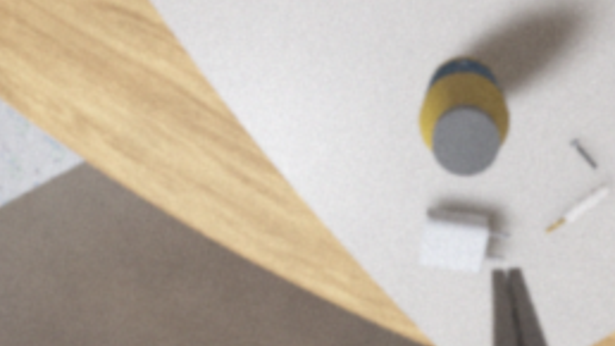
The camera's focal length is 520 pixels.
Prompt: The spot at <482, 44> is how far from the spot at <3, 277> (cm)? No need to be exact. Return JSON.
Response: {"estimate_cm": 69}

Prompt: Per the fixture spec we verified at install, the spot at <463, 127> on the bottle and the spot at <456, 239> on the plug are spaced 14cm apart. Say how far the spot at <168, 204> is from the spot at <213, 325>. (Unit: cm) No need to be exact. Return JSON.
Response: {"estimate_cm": 36}

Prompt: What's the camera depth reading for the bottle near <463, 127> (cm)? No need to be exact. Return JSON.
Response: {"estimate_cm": 20}

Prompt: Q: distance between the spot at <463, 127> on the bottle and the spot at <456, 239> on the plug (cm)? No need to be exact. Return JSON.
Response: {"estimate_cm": 14}

